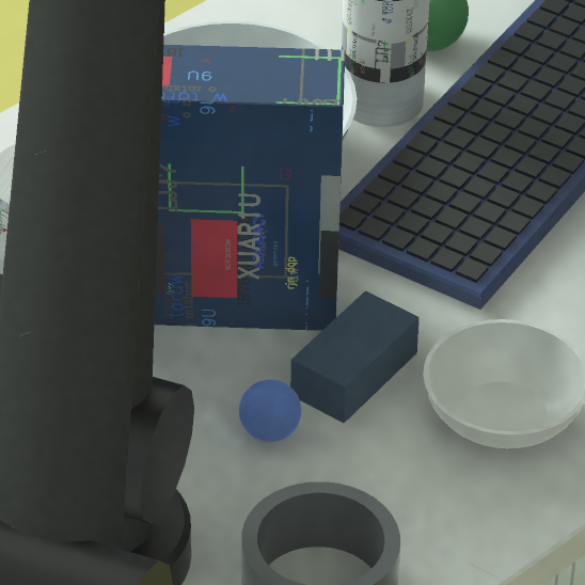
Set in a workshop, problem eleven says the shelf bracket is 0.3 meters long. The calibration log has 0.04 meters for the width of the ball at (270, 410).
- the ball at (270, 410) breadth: 0.04 meters
